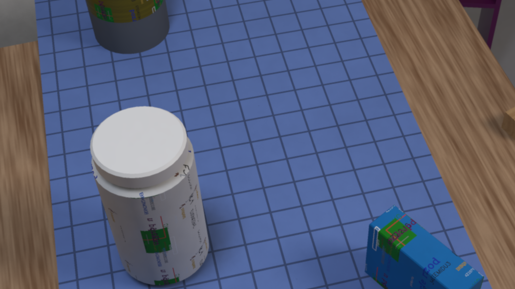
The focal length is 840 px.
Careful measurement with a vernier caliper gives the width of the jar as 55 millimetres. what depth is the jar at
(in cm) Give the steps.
Actual size ≈ 5.5 cm (from the question)
Edges: (105, 210), (198, 180)
Size in the image = √((198 - 105)² + (210 - 180)²) = 98 px
Distance from the camera = focal length × actual size / size in the image = 840 × 5.5 / 98 = 47.1 cm
